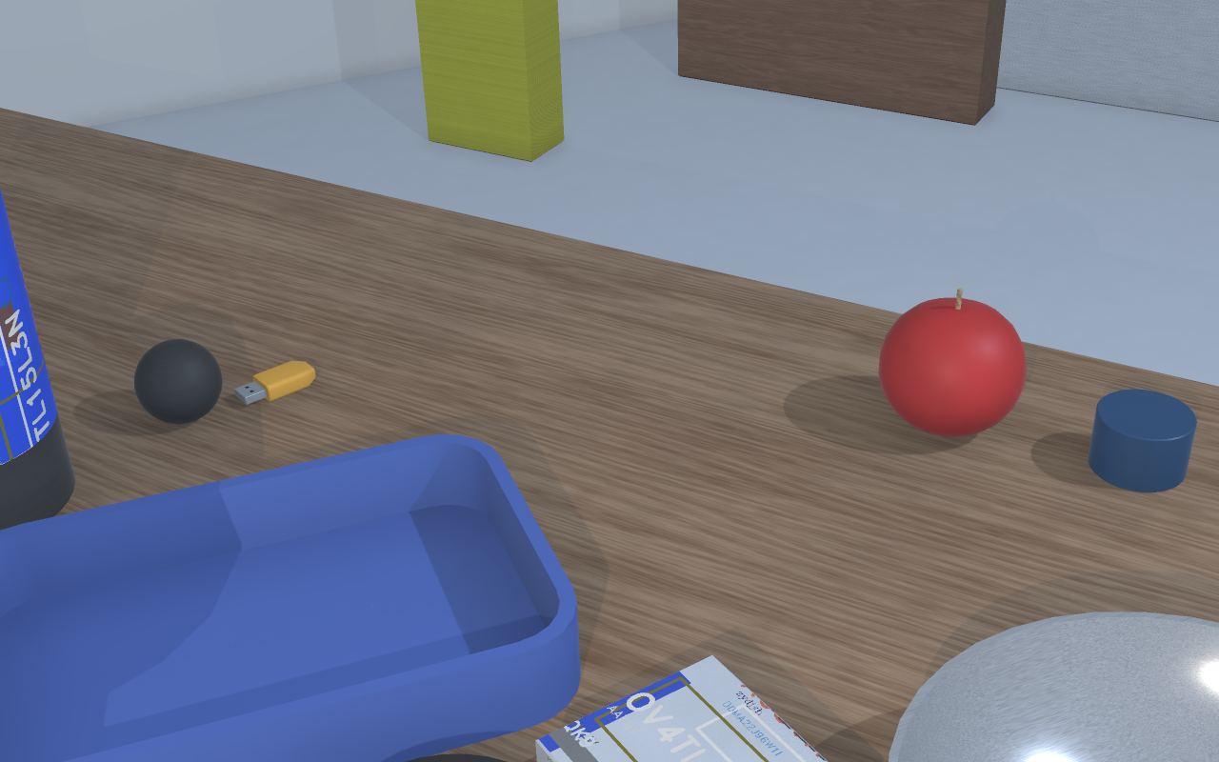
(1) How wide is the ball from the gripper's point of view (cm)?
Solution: Approx. 4.2 cm.
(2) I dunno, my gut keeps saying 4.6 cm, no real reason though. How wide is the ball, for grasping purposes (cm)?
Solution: Approx. 4.2 cm.
